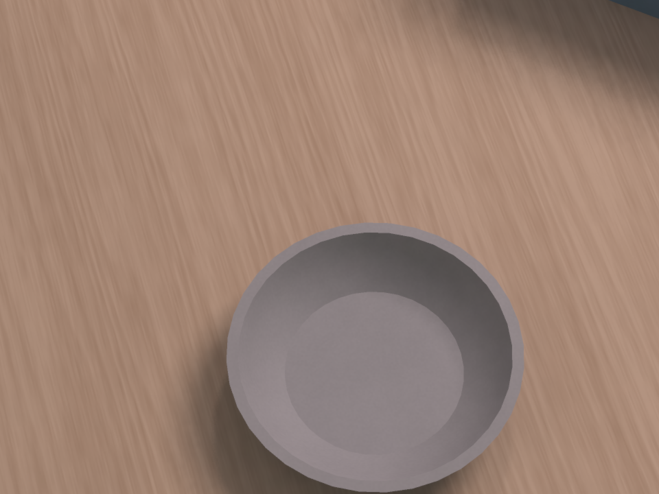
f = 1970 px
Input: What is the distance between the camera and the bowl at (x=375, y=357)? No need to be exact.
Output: roughly 52cm
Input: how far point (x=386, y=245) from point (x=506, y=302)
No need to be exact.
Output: roughly 4cm
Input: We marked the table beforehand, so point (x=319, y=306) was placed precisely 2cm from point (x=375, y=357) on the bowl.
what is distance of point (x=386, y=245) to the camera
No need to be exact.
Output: roughly 50cm
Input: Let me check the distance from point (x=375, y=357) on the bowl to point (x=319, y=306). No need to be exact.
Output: 2cm
